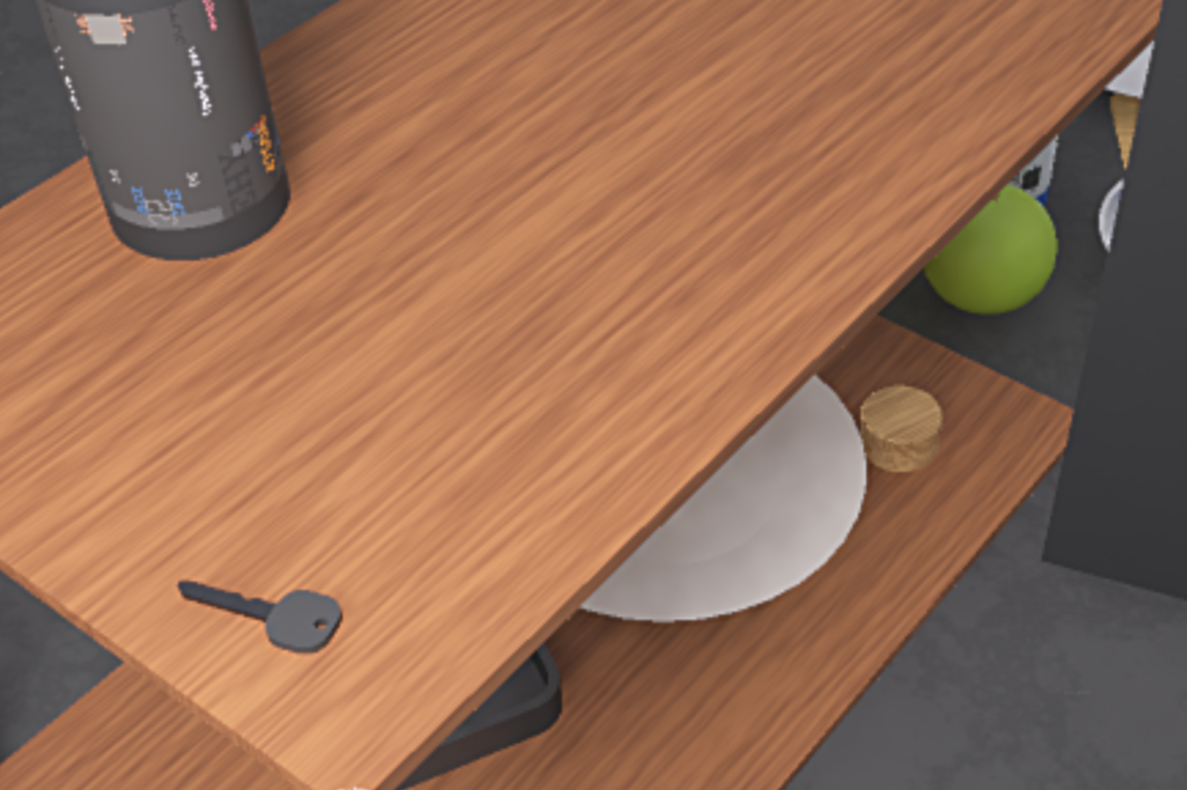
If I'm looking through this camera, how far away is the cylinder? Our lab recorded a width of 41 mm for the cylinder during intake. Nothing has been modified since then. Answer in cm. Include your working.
Actual size ~ 4.1 cm (from the question)
Edges: (862, 429), (938, 429)
Apparent size = 938 - 862 = 76 px
Focal length ~ 1710 px
Depth = focal length * actual size / apparent size = 1710 * 4.1 / 76 = 92.2 cm
